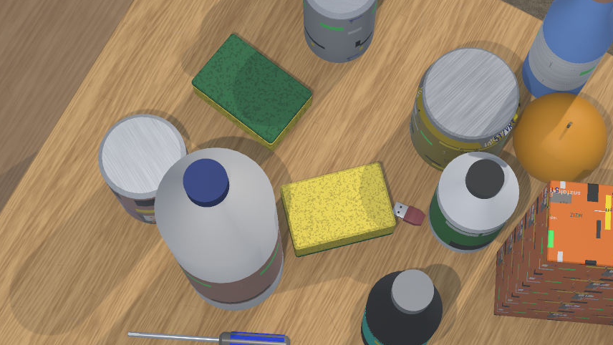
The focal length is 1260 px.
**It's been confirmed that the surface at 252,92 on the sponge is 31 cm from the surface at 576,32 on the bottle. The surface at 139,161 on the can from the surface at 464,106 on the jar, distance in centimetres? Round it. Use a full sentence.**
Measured in 3D, the distance from the surface at 139,161 on the can to the surface at 464,106 on the jar is 29 cm.

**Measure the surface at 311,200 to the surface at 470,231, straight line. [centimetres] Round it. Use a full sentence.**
The distance from the surface at 311,200 to the surface at 470,231 is 15 cm.

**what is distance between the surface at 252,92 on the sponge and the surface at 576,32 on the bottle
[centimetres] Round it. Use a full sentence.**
As the crow flies, the surface at 252,92 on the sponge to the surface at 576,32 on the bottle is 31 cm.

